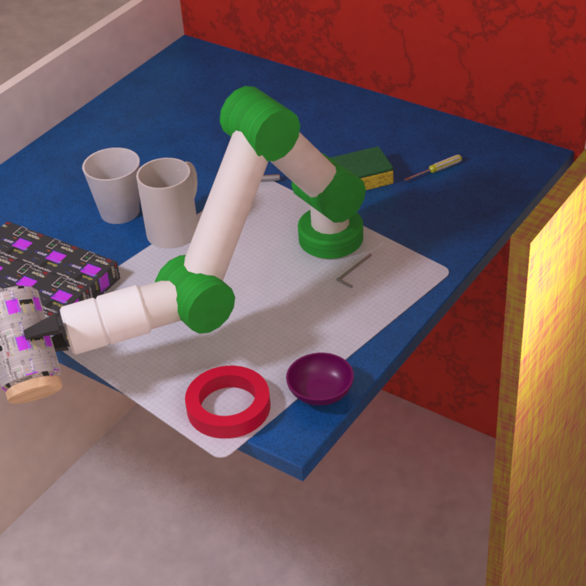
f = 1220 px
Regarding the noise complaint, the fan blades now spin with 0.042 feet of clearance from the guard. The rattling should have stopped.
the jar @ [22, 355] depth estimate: 5.2 feet
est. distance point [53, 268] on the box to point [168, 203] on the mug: 0.7 feet
